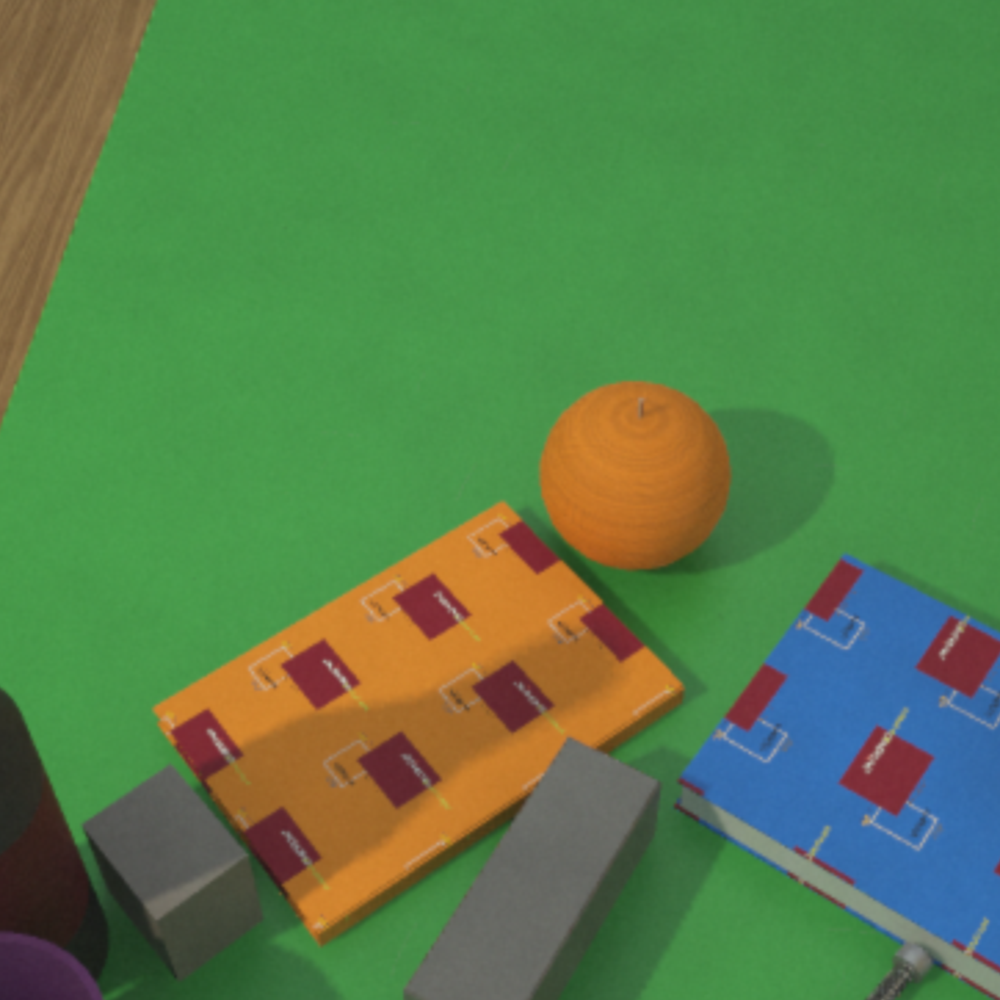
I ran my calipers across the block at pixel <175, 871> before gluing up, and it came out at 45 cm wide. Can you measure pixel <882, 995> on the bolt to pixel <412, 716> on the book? Approx. 202 mm.
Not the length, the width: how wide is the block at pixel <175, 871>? That 45 cm doesn't fit this picture. I'd estimate 45 mm.
